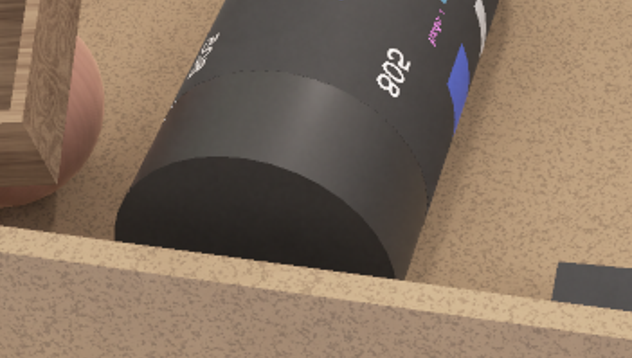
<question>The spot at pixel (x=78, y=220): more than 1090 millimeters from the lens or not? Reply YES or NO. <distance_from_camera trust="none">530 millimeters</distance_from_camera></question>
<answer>NO.</answer>
